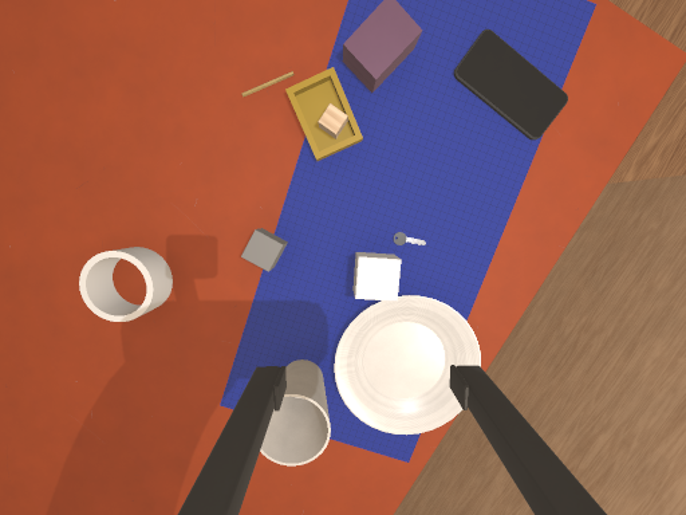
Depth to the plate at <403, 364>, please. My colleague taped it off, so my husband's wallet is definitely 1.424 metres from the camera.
0.466 metres
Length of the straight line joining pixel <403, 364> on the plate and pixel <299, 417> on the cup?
0.165 metres
